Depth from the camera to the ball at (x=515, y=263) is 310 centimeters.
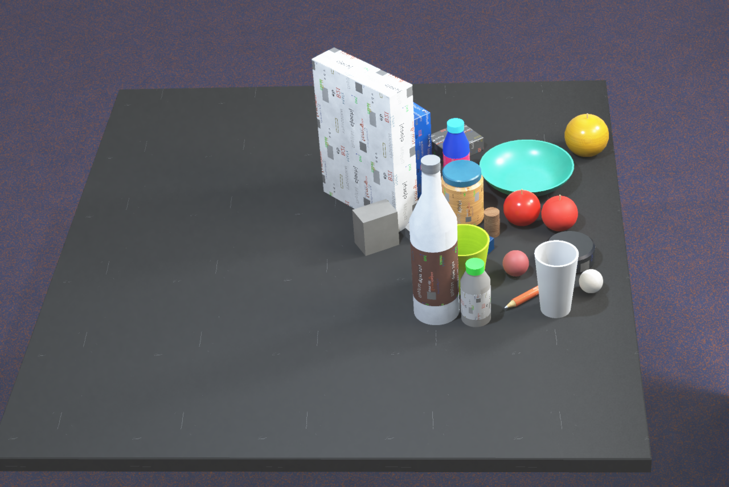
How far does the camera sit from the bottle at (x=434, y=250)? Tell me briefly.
The depth is 292 centimeters.
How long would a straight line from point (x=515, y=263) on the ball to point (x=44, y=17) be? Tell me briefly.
376 centimeters
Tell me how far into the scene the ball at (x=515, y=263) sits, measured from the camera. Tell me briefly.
I'll go with the given 310 centimeters.
